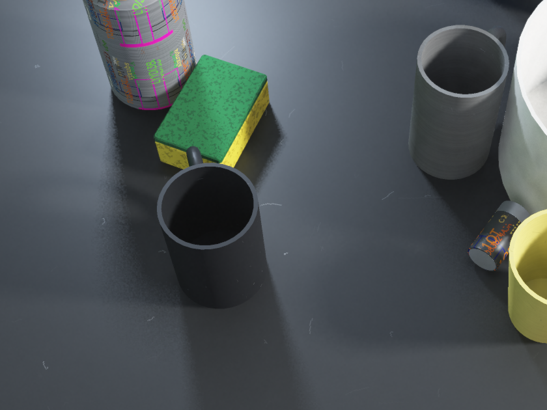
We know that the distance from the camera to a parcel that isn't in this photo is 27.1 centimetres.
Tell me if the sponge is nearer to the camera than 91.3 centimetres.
yes

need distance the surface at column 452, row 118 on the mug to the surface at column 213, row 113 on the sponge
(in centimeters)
18.9

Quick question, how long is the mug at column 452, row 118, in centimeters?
12.1

